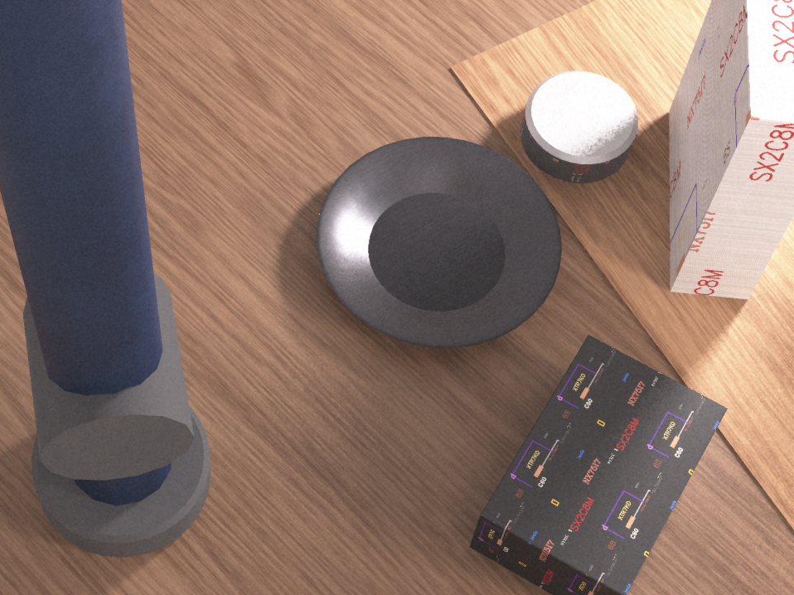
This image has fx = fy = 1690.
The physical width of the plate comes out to 17.8 centimetres.
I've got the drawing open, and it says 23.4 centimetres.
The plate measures 23.4 centimetres across.
